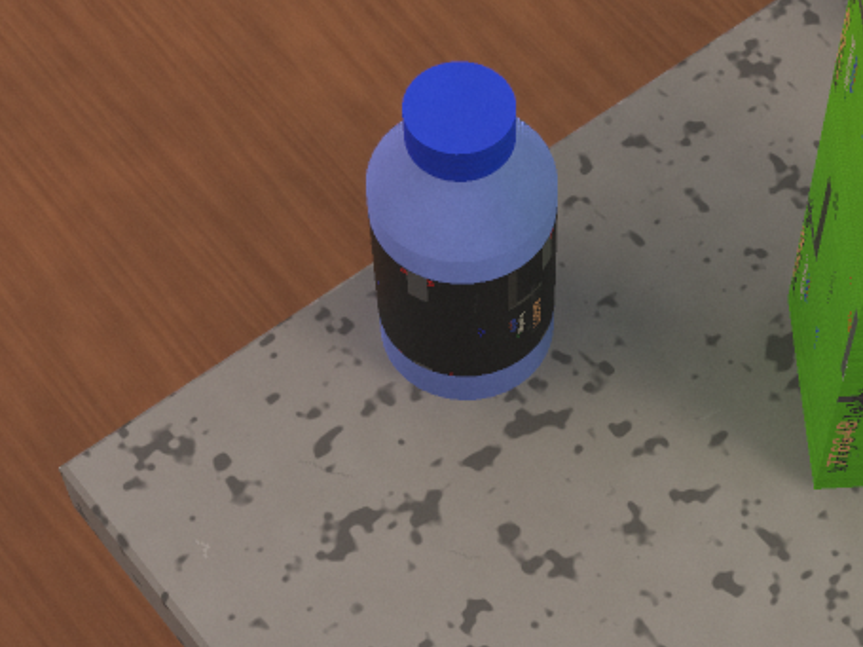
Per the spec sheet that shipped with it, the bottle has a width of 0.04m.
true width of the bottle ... 0.04m.
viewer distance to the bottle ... 0.47m.
